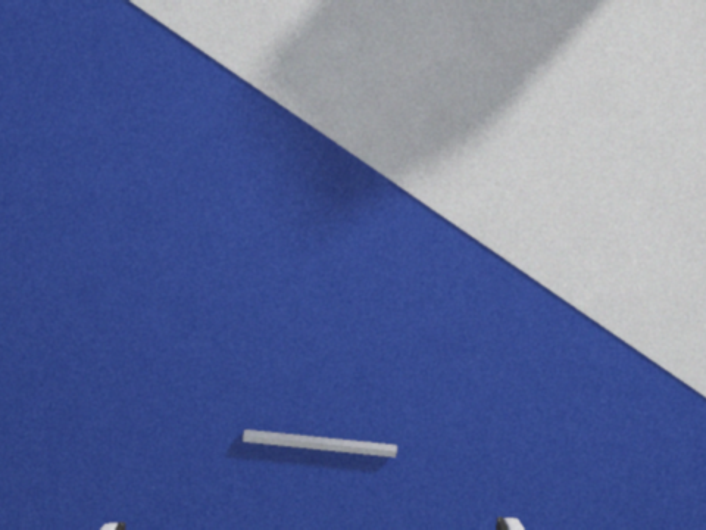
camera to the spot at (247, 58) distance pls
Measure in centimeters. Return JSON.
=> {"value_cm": 16}
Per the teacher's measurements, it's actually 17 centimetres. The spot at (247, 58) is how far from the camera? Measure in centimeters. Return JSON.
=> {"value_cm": 17}
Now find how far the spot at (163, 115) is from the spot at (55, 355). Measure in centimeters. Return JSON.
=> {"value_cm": 9.3}
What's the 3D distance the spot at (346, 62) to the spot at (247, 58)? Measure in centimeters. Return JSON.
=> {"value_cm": 3.1}
